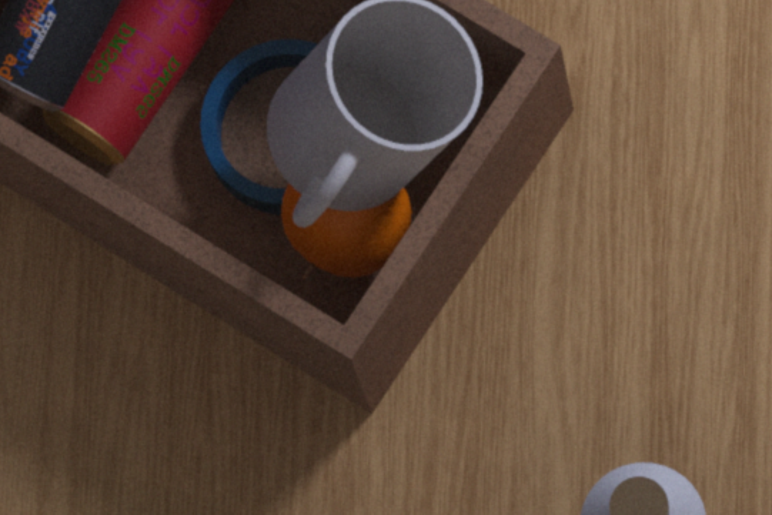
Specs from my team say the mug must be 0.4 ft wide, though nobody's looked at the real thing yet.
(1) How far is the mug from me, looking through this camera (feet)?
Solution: 10.5 ft.
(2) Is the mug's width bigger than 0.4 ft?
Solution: No.
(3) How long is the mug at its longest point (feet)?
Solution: 0.4 ft.
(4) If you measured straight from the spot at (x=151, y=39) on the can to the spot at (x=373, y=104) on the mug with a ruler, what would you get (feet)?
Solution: 0.4 ft.
